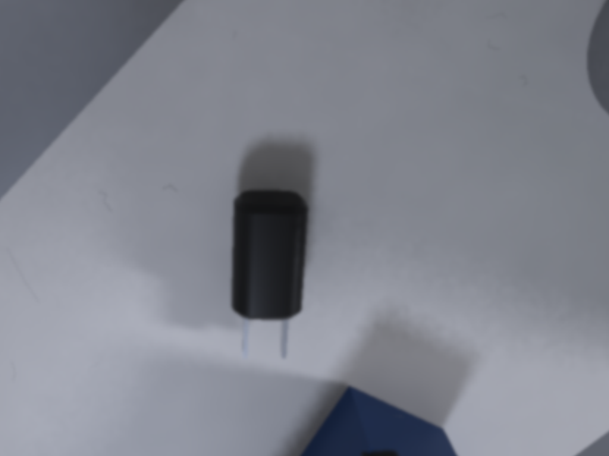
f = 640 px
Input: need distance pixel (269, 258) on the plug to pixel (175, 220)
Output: 35mm.
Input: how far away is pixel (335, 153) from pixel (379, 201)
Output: 22mm.
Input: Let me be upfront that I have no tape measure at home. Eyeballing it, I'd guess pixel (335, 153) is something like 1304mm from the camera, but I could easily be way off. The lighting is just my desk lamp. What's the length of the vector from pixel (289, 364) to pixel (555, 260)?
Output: 97mm.
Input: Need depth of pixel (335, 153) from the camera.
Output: 200mm.
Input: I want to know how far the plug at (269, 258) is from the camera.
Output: 189mm.
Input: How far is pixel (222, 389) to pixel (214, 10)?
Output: 128mm.
